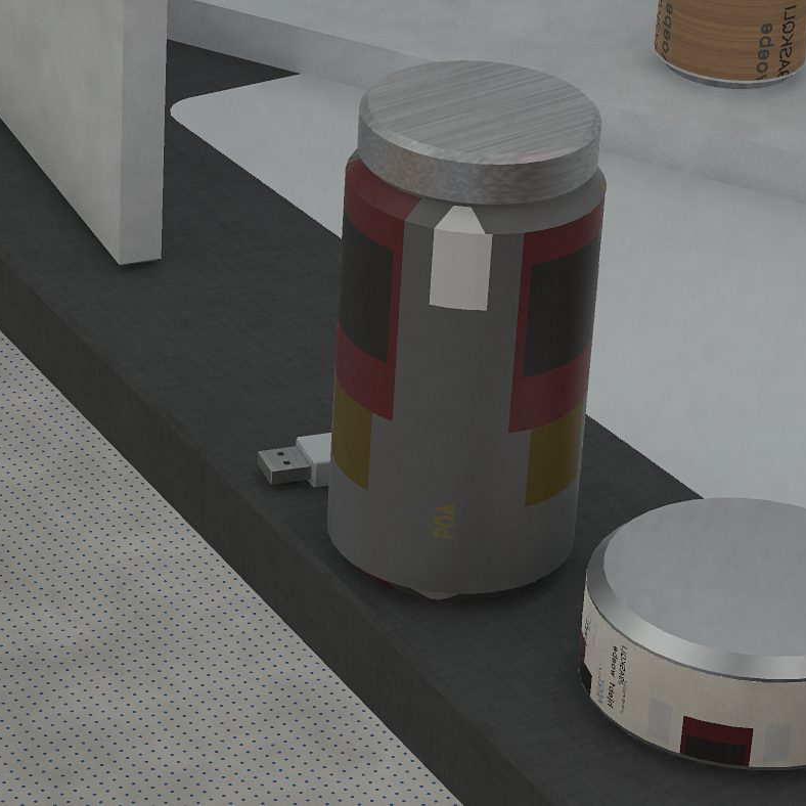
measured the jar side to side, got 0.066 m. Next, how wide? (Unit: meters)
0.066 m
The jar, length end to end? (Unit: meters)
0.142 m
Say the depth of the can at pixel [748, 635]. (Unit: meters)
0.861 m
